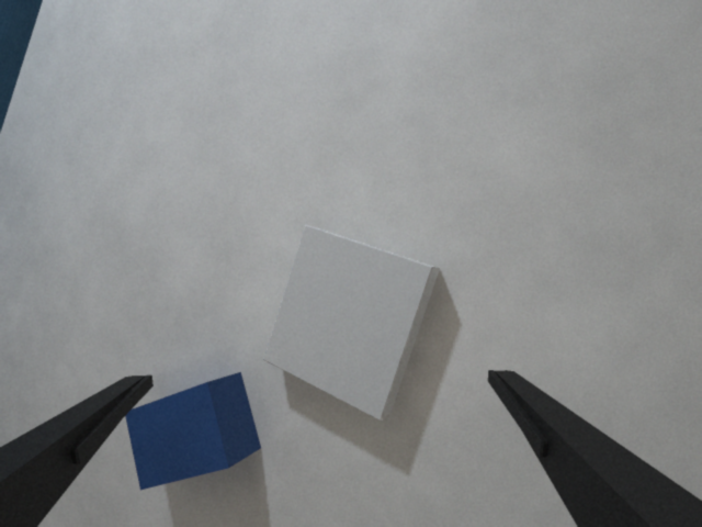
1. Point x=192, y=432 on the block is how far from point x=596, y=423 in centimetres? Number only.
23.5
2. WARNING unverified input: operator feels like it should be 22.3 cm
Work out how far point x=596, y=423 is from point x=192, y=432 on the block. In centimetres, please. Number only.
23.5
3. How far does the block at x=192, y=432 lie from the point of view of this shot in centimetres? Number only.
25.5
